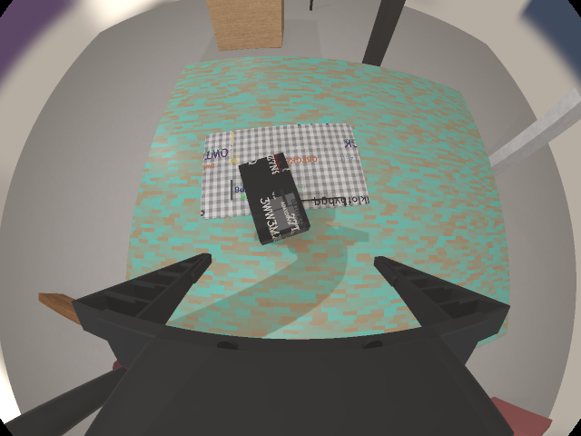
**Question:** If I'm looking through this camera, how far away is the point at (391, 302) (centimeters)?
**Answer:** about 39.8 cm

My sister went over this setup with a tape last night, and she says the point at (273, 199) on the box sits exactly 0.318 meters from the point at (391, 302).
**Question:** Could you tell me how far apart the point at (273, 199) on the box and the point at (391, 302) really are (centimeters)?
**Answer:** 31.8 cm

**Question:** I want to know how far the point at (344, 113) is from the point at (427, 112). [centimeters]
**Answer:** about 28.9 cm

